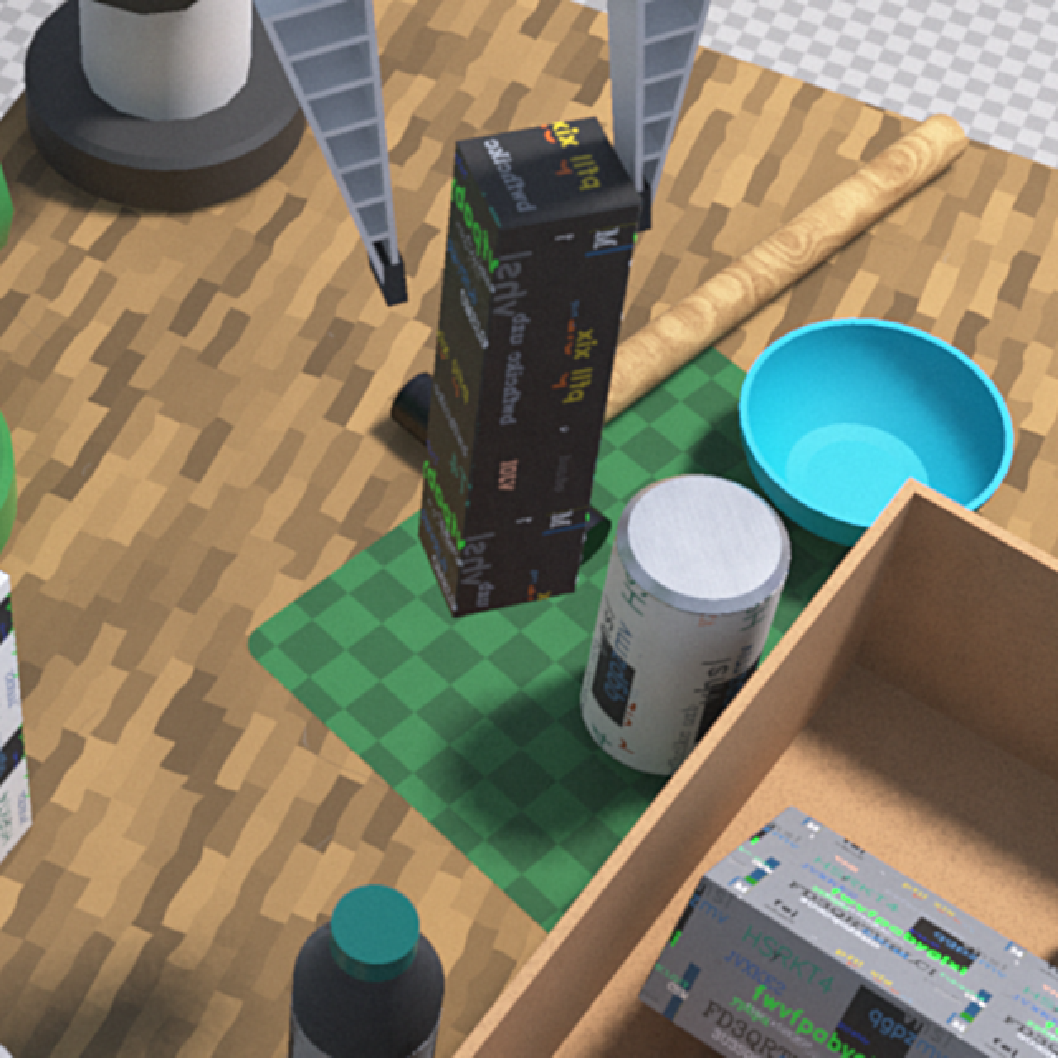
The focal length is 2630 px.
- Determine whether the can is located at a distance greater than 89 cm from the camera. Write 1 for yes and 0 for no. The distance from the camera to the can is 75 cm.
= 0
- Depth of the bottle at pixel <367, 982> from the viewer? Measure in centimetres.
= 68
